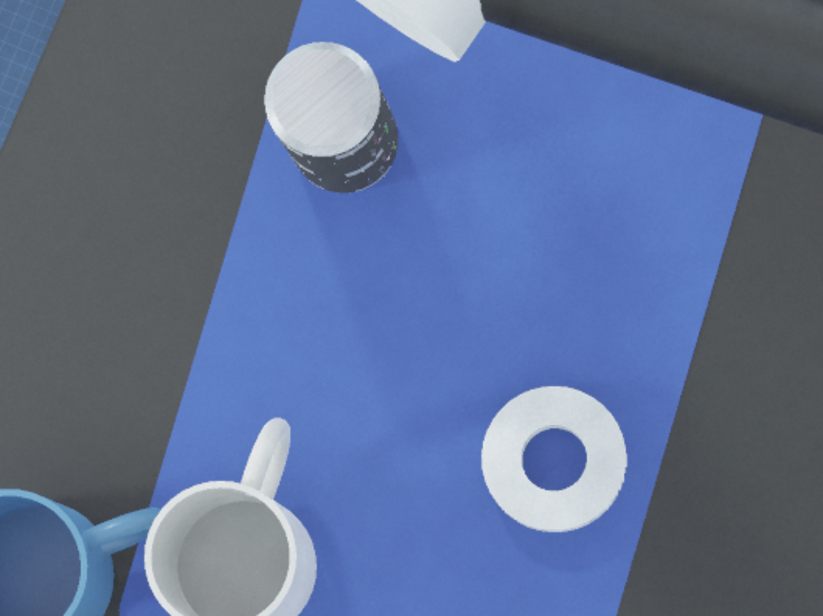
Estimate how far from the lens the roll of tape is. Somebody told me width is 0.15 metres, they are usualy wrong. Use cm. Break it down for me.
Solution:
Physical span ≈ 7.0 cm
Edges: (503, 407), (605, 509)
Span in the image = √((605 − 503)² + (509 − 407)²) = 144 px
Focal length ≈ 4180 px
Distance from the camera = focal length × physical span ÷ span in the image = 4180 × 7.0 ÷ 144 = 203.2 cm
